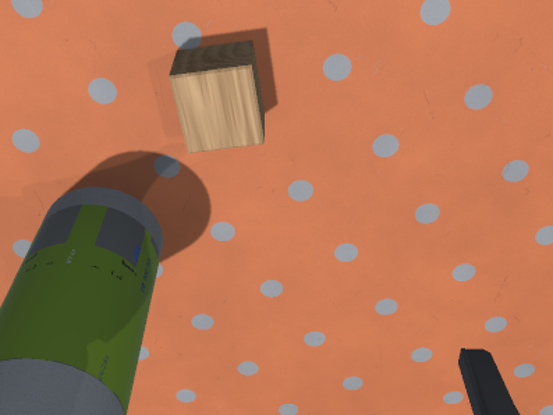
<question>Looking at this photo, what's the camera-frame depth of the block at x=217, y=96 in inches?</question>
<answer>9.9</answer>
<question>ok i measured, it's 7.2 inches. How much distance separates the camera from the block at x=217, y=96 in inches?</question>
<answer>7.2</answer>
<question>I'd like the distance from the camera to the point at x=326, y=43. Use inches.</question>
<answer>7.7</answer>
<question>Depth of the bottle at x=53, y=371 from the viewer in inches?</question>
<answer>6.3</answer>
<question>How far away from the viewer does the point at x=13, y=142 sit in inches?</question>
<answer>8.4</answer>
